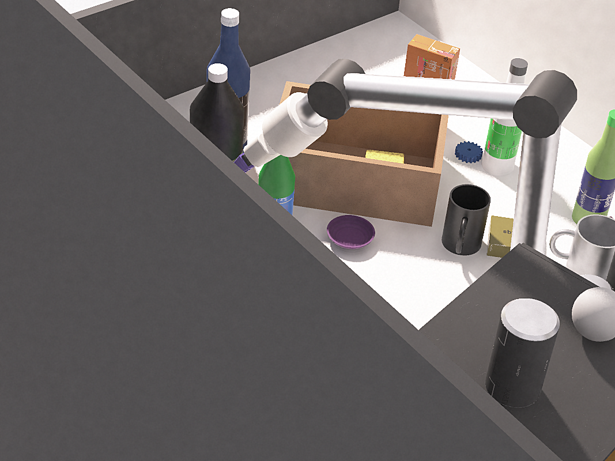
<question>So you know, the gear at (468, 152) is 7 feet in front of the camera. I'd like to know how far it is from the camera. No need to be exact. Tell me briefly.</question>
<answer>7 feet, going by the figure you gave.</answer>
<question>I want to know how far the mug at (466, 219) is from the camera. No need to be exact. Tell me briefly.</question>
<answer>Depth: 6 feet.</answer>
